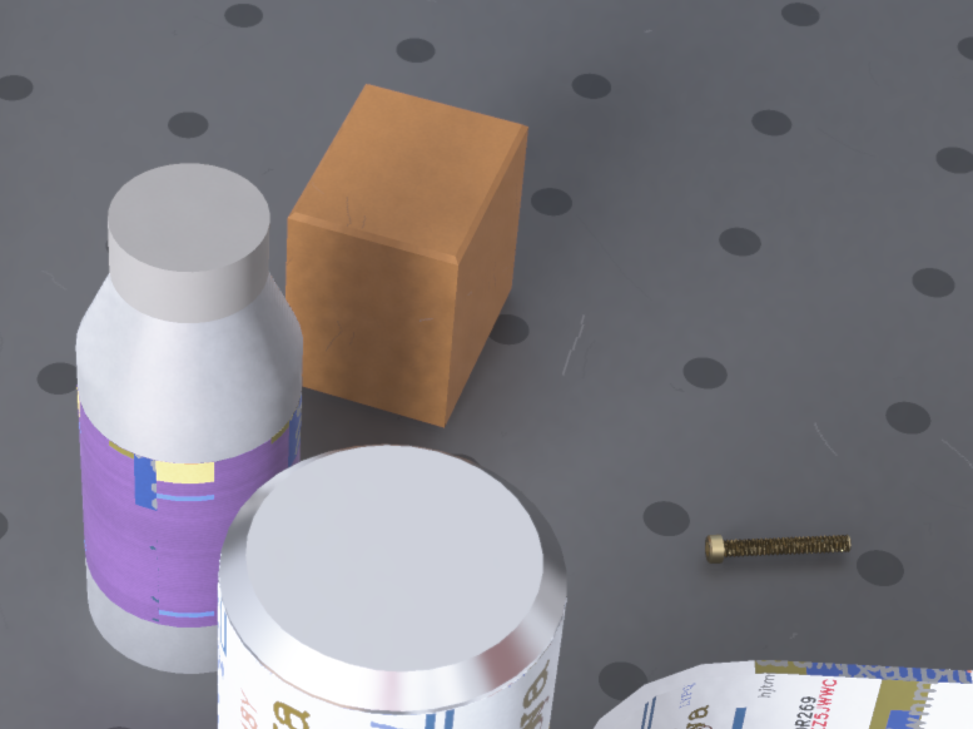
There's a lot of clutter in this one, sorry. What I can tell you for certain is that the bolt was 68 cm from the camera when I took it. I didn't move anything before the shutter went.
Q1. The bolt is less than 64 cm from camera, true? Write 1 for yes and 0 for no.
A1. 0

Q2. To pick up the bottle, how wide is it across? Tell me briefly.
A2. In reality, the bottle is 5 cm wide.

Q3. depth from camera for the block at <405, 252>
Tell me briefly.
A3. The distance between the lens and the block at <405, 252> is 68 cm.

